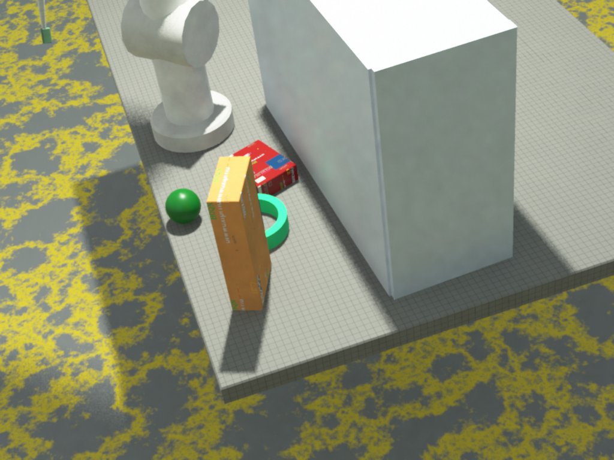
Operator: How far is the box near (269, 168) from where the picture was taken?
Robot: 1.45 meters.
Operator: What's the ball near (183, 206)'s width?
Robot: Approximately 0.05 meters.
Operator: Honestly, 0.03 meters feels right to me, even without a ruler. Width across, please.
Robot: Close to 0.05 meters.
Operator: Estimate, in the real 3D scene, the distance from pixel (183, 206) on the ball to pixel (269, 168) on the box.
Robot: About 0.14 meters, straight-line.
